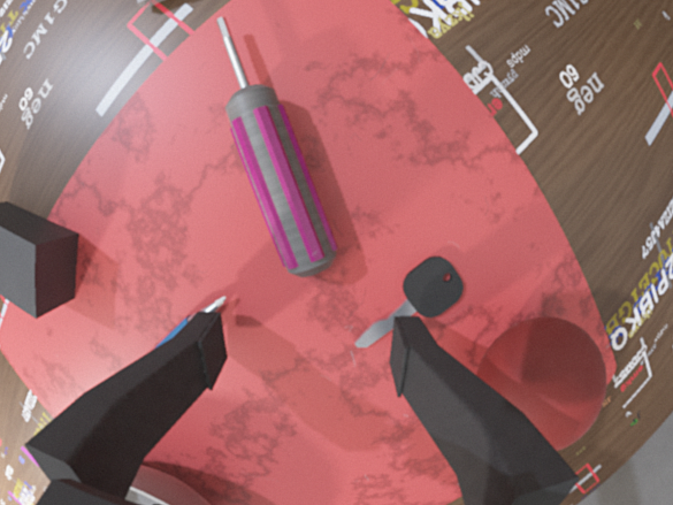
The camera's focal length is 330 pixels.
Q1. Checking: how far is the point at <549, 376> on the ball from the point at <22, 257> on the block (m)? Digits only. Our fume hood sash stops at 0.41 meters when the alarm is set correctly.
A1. 0.206

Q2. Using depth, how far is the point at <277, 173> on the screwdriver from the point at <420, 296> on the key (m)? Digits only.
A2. 0.071

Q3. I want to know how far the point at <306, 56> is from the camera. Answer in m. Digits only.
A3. 0.111

